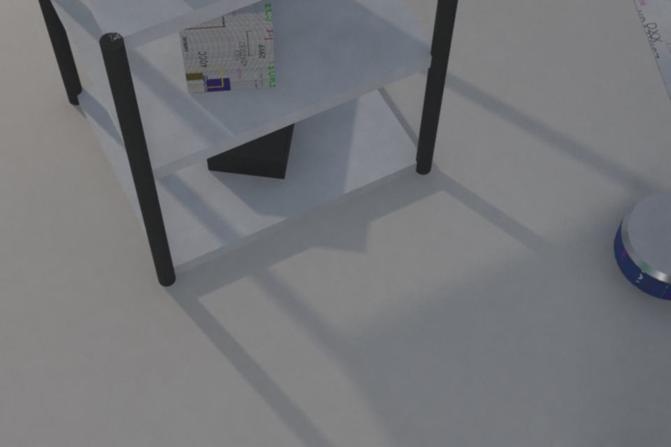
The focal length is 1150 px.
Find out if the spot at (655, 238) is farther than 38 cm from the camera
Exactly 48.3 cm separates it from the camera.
Yes.
